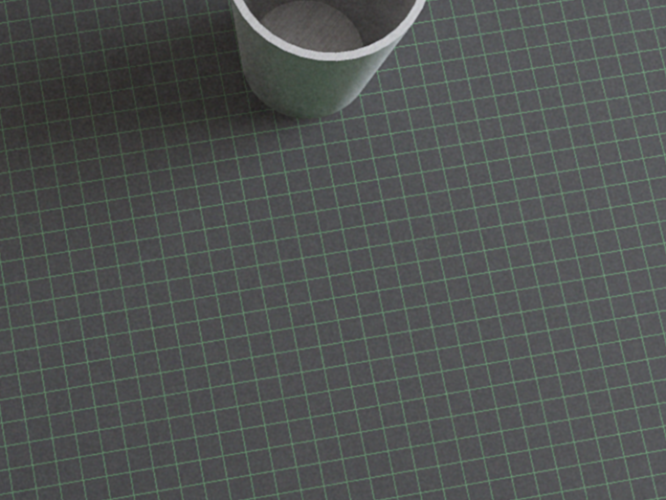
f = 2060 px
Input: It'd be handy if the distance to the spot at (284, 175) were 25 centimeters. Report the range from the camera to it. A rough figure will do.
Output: approx. 85 centimeters
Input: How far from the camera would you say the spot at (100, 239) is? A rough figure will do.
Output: approx. 83 centimeters
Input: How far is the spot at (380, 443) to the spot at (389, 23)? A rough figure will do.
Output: approx. 17 centimeters
